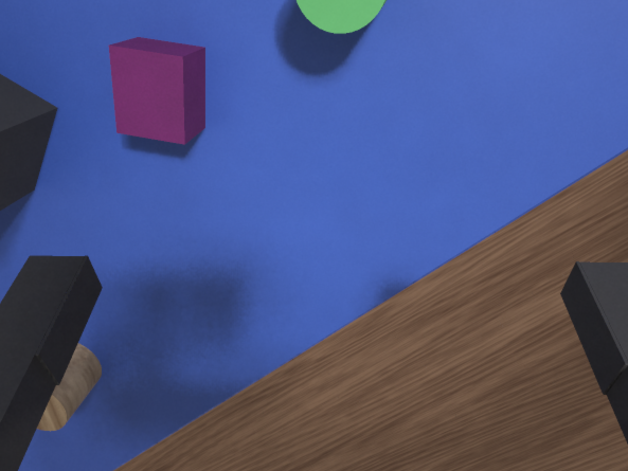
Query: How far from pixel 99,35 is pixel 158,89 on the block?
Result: 4.4 centimeters
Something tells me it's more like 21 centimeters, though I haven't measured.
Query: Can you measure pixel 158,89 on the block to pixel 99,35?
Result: 4.4 centimeters
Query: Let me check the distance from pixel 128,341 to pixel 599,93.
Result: 26.7 centimeters
